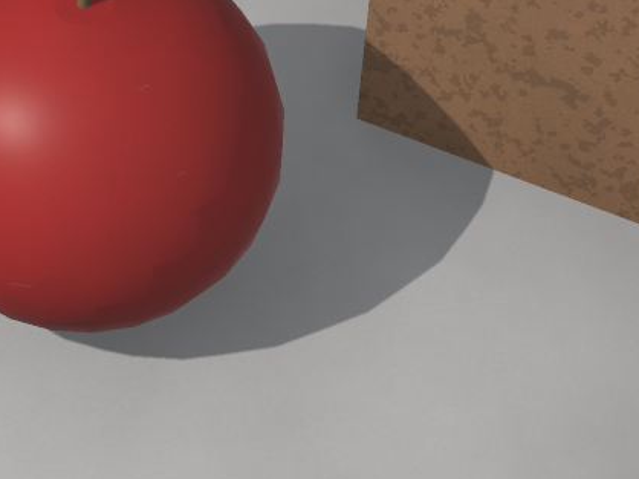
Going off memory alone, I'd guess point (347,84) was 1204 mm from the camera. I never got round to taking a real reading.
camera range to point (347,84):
585 mm.
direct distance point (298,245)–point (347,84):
49 mm.
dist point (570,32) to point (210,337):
98 mm.
